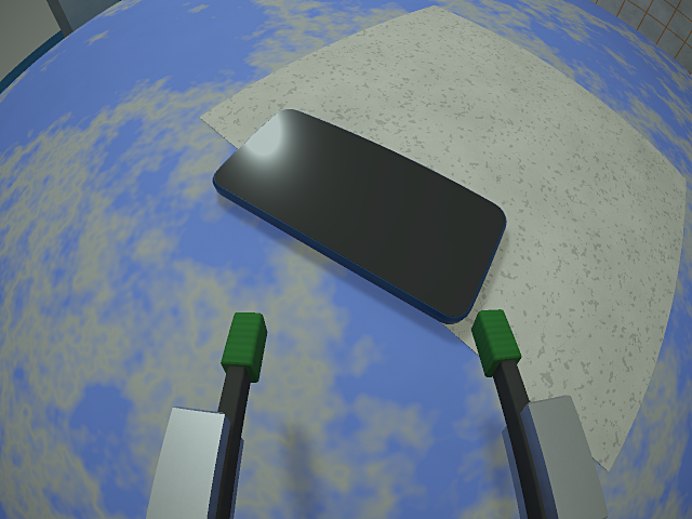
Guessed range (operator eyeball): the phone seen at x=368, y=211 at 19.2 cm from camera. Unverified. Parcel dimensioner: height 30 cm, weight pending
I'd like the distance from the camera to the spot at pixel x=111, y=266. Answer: 16.1 cm
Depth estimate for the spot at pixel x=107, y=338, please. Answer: 14.3 cm
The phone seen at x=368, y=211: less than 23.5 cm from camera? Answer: yep
